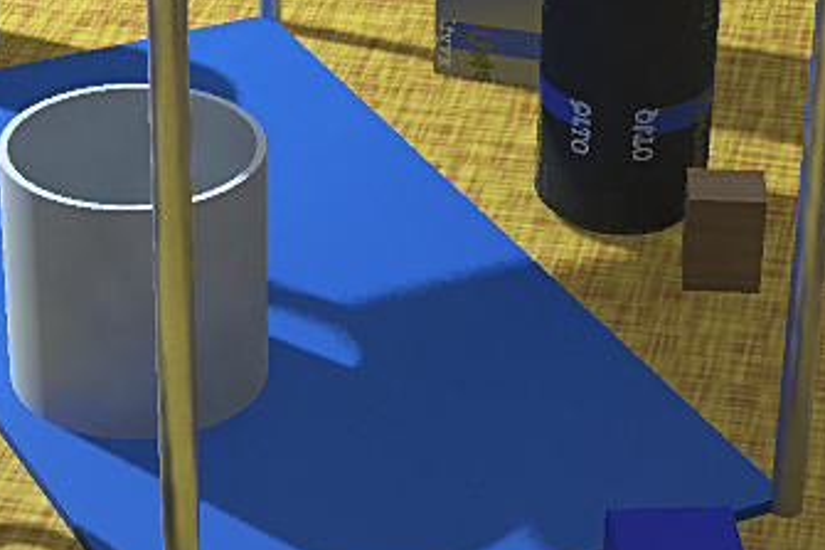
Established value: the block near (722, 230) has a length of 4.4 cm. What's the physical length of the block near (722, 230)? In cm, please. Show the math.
True size ~ 4.4 cm (from the question)
No estimate is needed, so the answer is 4.4 cm.
